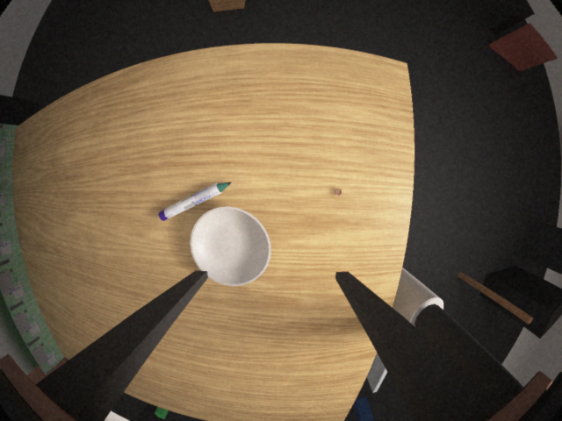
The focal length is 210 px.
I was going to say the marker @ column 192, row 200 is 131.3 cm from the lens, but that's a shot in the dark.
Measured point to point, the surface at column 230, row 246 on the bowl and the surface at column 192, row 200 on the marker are 8.8 cm apart.
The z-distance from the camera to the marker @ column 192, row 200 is 28.9 cm.
